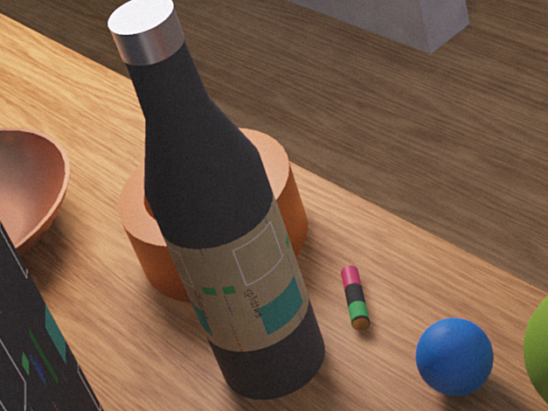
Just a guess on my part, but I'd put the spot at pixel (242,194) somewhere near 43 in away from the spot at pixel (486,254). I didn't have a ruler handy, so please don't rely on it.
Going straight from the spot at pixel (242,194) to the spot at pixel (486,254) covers 50.2 in.
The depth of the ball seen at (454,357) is 23.5 in.
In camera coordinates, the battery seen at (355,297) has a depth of 26.8 in.
